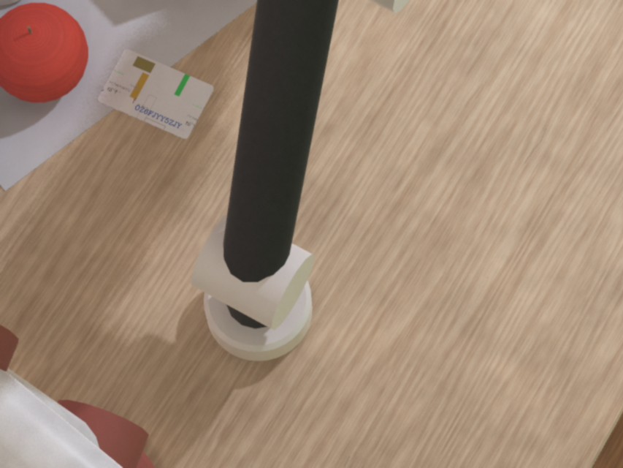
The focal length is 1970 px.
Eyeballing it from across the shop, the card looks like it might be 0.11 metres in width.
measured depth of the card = 1.68 metres.
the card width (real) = 0.05 metres.
